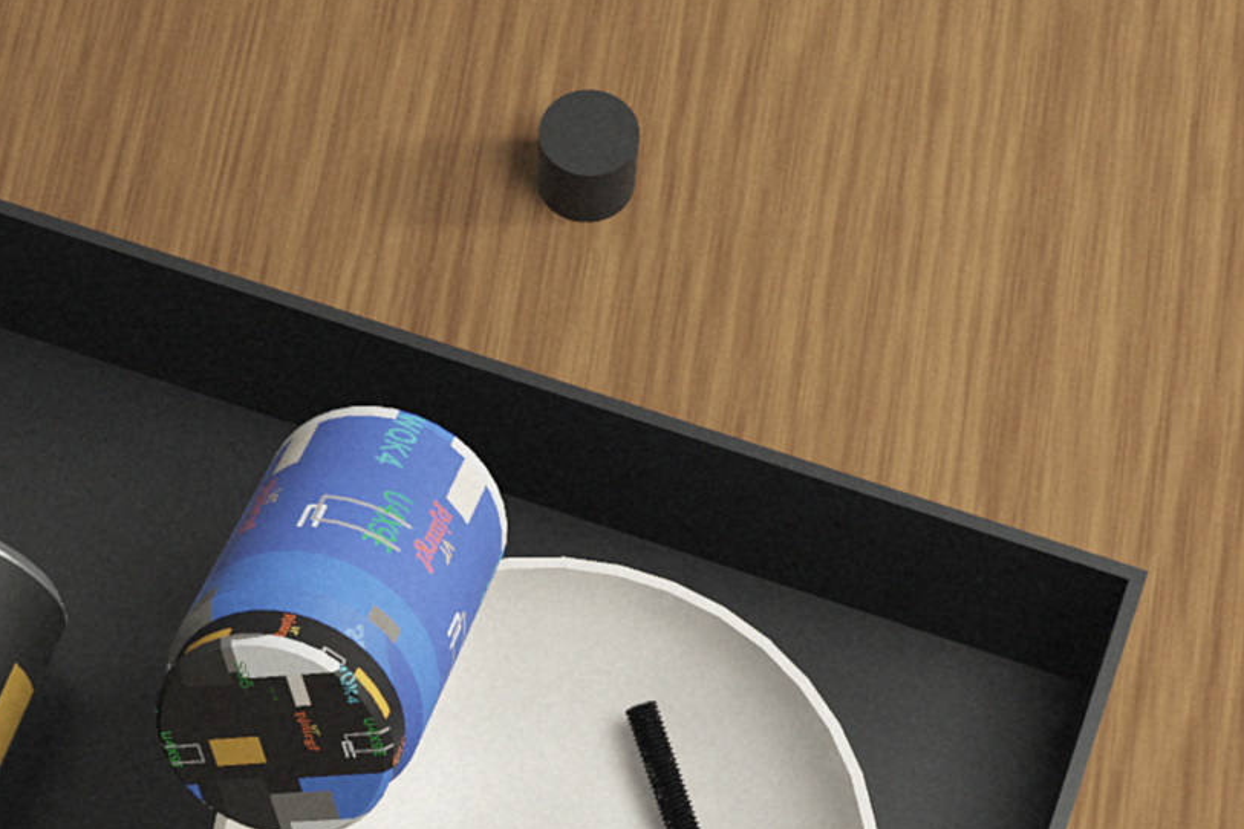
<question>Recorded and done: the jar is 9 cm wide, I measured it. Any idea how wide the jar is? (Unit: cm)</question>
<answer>9 centimeters.</answer>
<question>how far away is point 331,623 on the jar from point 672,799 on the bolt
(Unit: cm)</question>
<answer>21.7 centimeters.</answer>
